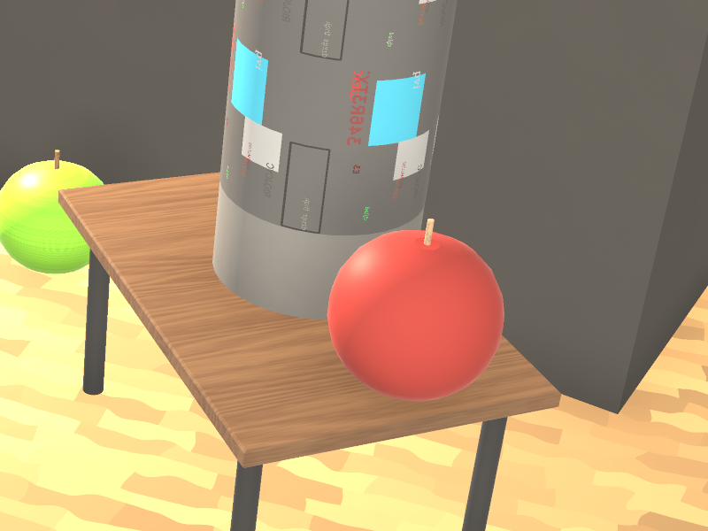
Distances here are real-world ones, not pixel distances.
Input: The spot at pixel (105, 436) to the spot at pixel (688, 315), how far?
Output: The direct distance between the spot at pixel (105, 436) and the spot at pixel (688, 315) works out to 350 millimetres.
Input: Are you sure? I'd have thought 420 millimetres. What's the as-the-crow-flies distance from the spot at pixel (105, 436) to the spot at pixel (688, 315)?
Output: Taking depth into account, the spot at pixel (105, 436) and the spot at pixel (688, 315) are 350 millimetres apart.
